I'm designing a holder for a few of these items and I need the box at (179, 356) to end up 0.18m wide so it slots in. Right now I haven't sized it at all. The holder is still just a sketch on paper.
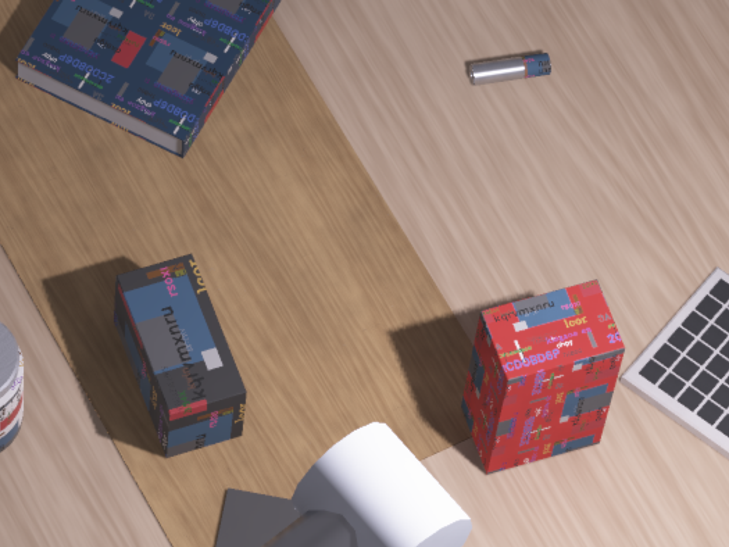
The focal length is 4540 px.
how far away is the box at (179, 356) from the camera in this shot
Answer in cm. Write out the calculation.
Physical size ≈ 8.0 cm
Edges: (133, 373), (224, 338)
Size in the image = √((224 - 133)² + (373 - 338)²) = 97 px
Depth = focal length × physical size / size in the image = 4540 × 8.0 / 97 = 374.4 cm
